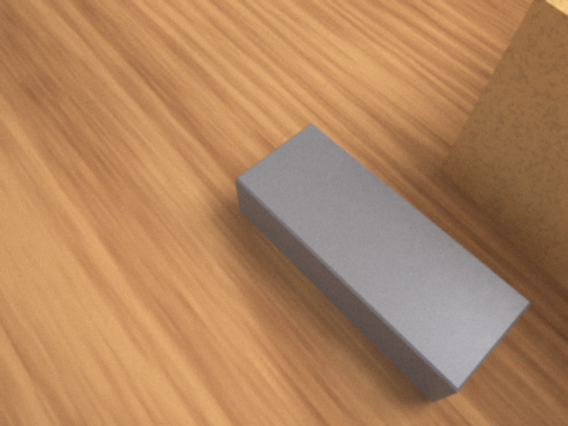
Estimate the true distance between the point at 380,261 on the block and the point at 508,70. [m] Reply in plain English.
My estimate is 0.106 m.
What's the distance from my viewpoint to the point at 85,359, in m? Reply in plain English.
Around 0.224 m.
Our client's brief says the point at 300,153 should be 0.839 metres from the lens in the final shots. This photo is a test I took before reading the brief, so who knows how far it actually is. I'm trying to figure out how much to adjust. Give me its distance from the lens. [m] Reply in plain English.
About 0.242 m from the camera.
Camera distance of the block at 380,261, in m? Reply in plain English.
Around 0.213 m.
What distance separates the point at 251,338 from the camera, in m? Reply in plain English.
I'd estimate 0.231 m.
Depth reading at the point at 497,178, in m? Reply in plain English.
0.248 m.
